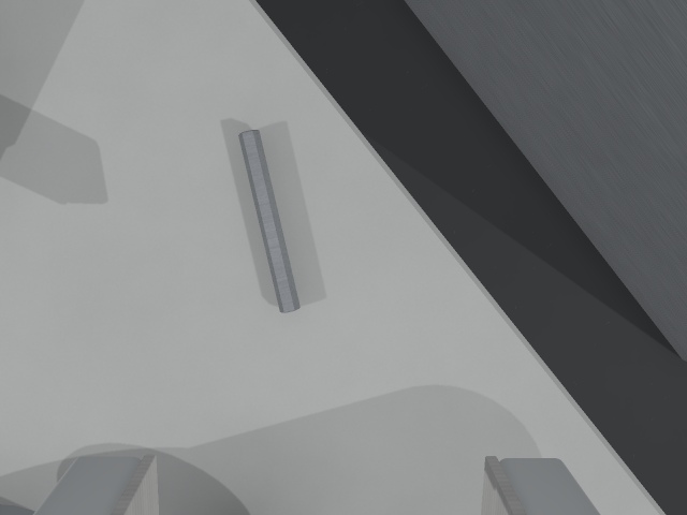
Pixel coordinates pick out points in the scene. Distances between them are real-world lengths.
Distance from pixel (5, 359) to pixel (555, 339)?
about 1004 mm

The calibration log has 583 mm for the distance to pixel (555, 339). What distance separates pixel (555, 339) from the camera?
583 mm

